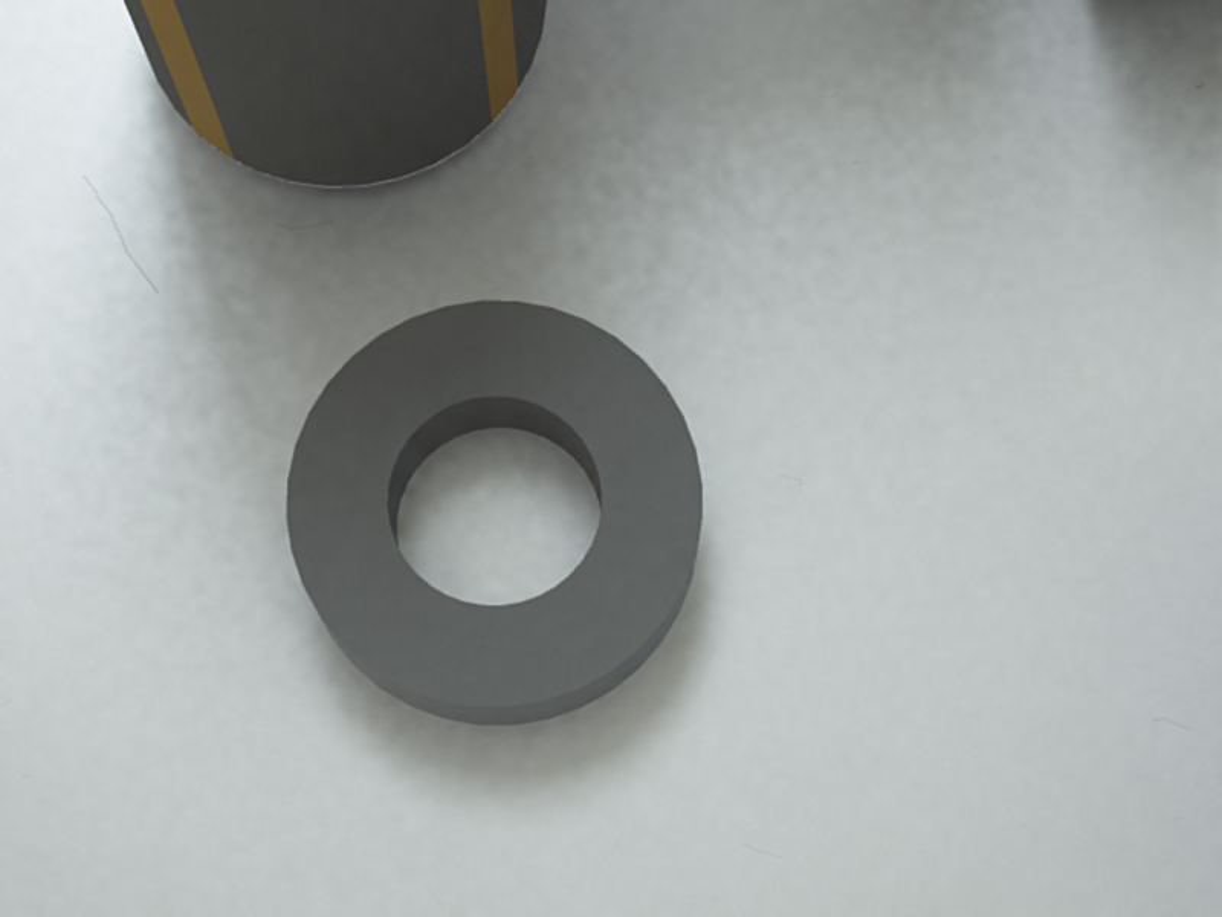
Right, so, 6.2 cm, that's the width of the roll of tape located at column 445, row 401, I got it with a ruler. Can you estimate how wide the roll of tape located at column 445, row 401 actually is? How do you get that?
Actual size = 6.2 cm, as given
So the width is 6.2 cm.
